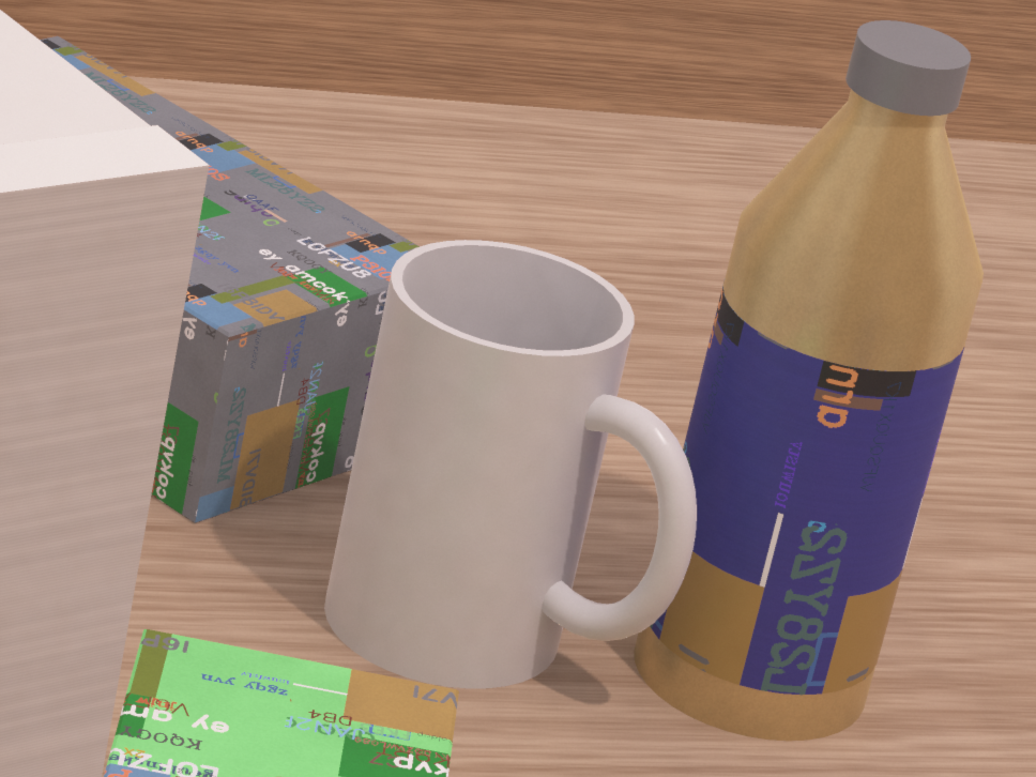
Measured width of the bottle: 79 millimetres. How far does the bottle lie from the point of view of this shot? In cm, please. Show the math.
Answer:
Actual span ≈ 7.9 cm (given)
Edges: (708, 349), (946, 409)
Span in pixels = √((946 - 708)² + (409 - 349)²) = 245 px
Focal length ≈ 4040 px
Distance = focal length · actual span / span in pixels = 4040 · 7.9 / 245 = 130.3 cm
